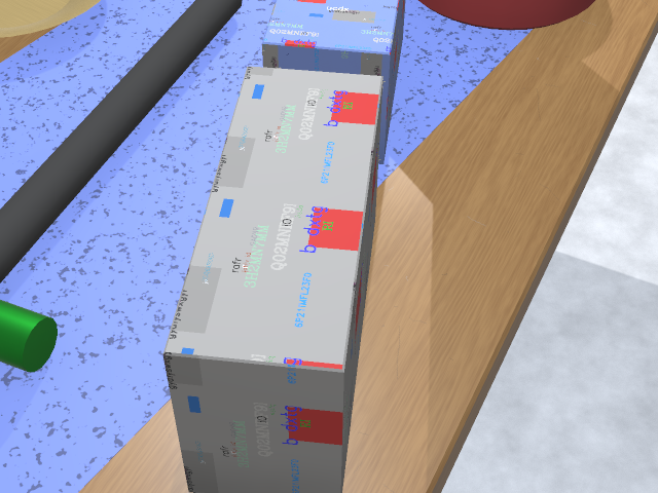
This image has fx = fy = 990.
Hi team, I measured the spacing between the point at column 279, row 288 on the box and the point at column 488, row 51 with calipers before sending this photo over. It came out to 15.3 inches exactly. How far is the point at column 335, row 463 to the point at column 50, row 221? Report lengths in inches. 10.2 inches
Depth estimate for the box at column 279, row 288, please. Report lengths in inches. 17.4 inches
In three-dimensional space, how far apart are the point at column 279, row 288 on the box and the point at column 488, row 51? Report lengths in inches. 15.3 inches
